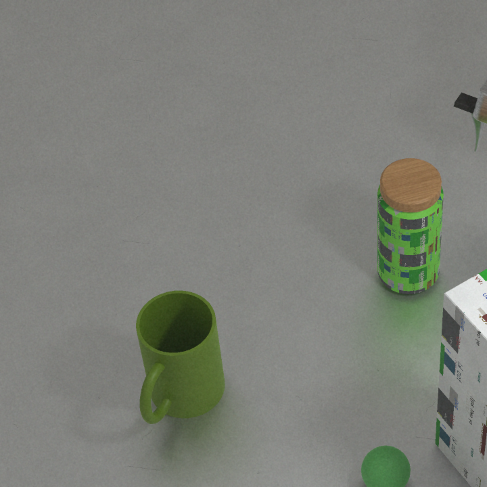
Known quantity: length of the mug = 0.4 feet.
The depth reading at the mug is 4.4 feet.
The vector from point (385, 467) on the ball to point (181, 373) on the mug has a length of 0.7 feet.
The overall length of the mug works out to 0.4 feet.
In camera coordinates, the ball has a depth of 4.4 feet.
